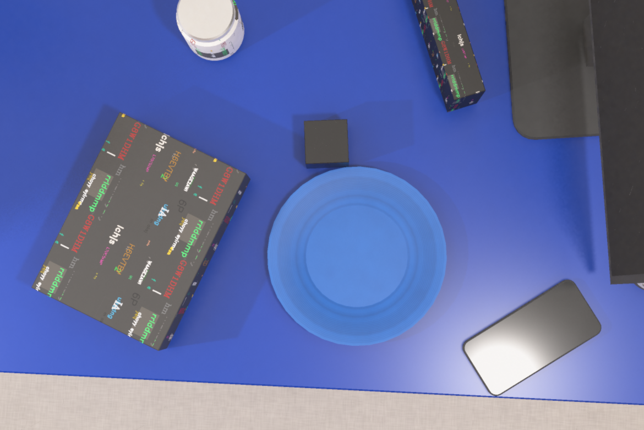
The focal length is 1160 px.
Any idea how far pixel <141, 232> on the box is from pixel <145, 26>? I'd say 0.9 feet.
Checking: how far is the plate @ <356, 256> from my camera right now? It's about 4.5 feet away.
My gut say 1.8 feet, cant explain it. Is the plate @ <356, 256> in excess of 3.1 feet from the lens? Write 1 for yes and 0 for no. 1
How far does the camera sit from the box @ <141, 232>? Maybe 4.3 feet.
